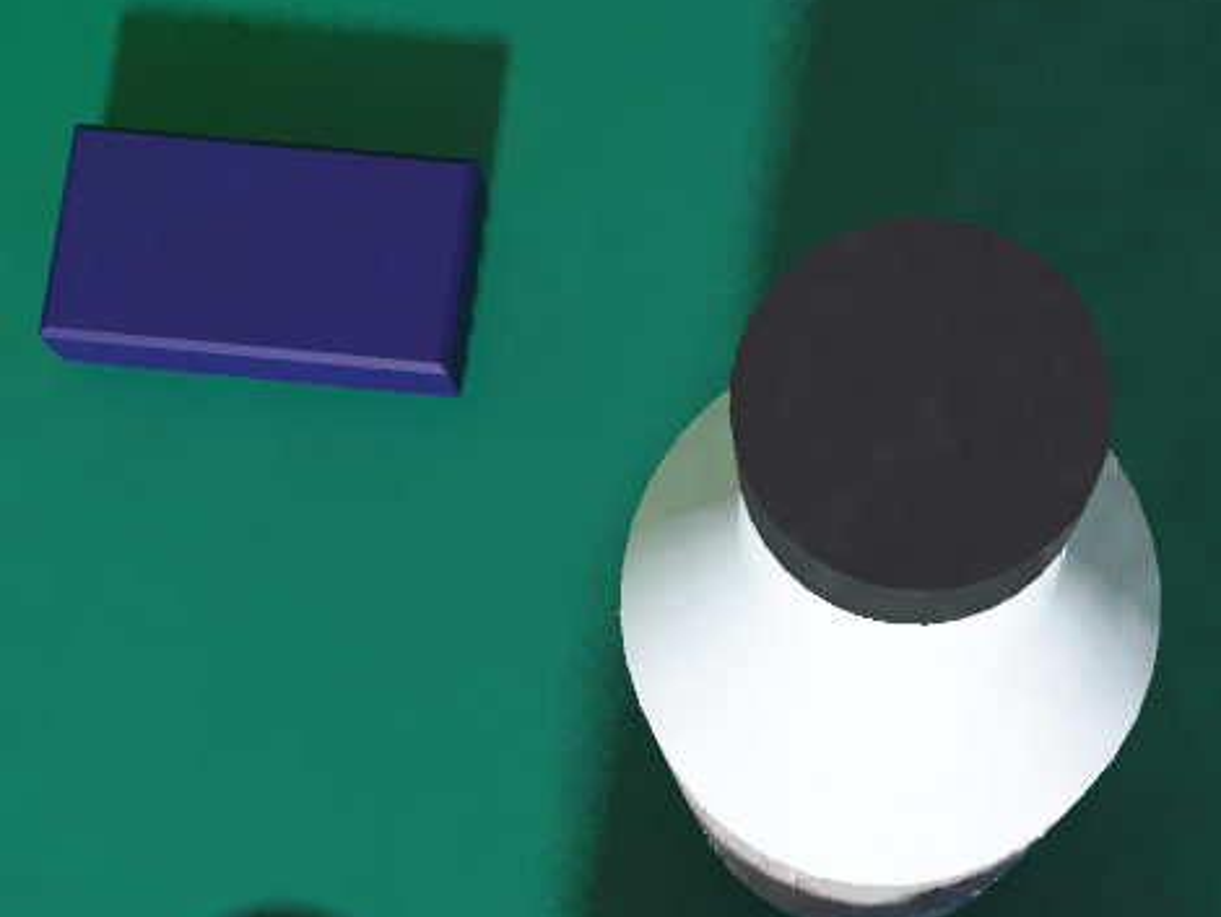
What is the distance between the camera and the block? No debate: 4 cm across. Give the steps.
Physical size ≈ 4.0 cm (as stated)
Opposite edges: (252, 378), (274, 140)
Apparent size = √((274 − 252)² + (378 − 140)²) = 239 px
Focal length ≈ 2730 px
Distance from the camera = focal length × physical size ÷ apparent size = 2730 × 4.0 ÷ 239 = 45.7 cm
